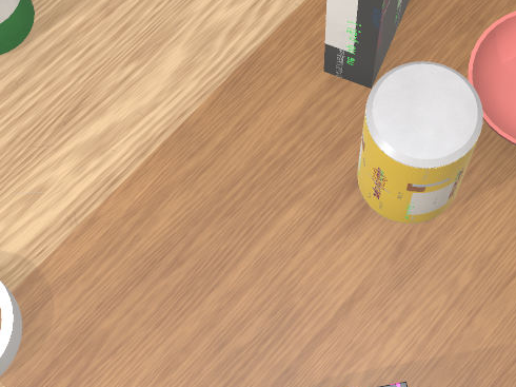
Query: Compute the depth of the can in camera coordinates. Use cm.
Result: 63.6
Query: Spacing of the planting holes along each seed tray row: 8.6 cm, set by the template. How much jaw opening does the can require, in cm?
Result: 7
